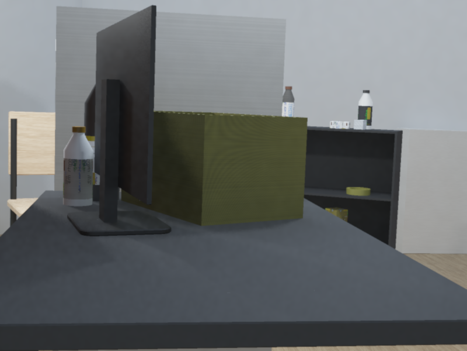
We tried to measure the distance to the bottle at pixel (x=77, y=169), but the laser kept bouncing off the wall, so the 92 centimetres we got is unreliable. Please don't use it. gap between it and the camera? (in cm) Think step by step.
True span ≈ 6.4 cm
Opposite edges: (64, 165), (92, 166)
Span in the image = √((92 − 64)² + (166 − 165)²) = 28 px
Focal length ≈ 690 px
Distance from the camera = focal length × true span ÷ span in the image = 690 × 6.4 ÷ 28 = 157.7 cm
